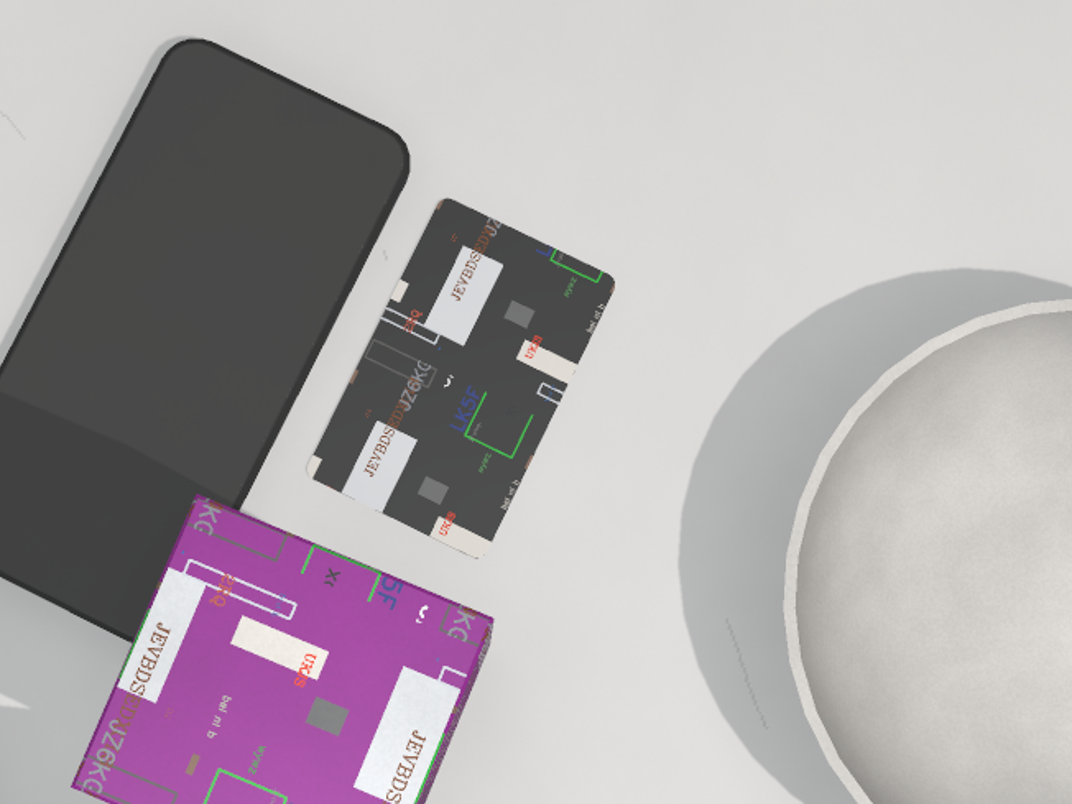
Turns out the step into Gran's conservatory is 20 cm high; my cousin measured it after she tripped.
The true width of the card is 5 cm.
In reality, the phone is 8 cm wide.
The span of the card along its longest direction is 9 cm.
